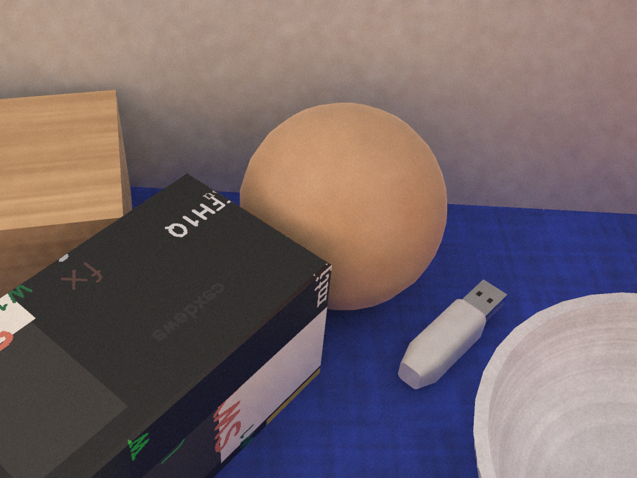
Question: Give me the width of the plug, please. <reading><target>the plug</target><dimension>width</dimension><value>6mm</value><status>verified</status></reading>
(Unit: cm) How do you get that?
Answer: Actual span ≈ 0.6 cm (your figure)
So the width is 0.6 cm.
